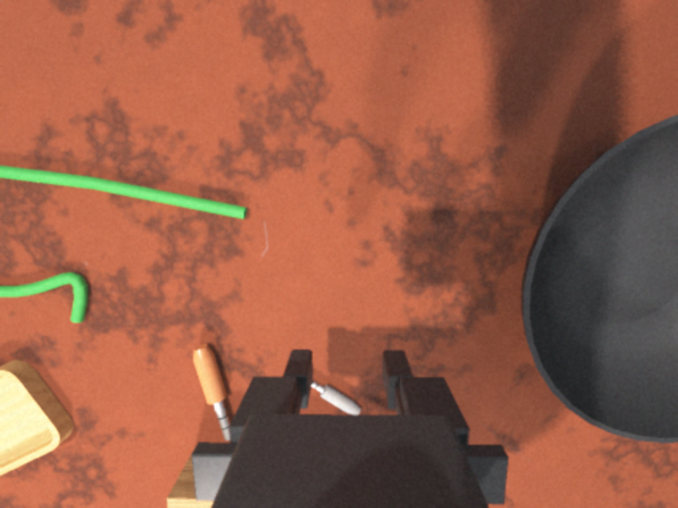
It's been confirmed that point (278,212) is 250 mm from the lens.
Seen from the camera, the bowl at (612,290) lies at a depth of 255 mm.
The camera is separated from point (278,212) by 250 mm.
